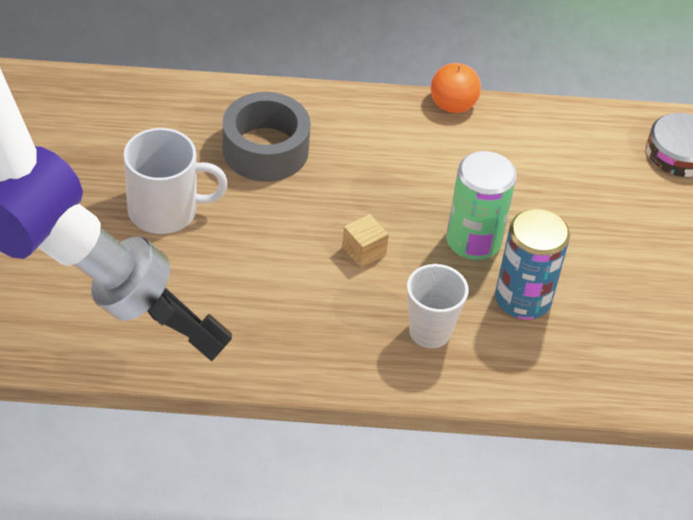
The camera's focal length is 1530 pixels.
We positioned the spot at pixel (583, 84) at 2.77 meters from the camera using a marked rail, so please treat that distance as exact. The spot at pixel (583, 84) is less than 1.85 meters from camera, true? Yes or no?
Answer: No.
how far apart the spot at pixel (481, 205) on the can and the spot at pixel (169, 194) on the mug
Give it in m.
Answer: ~0.29 meters.
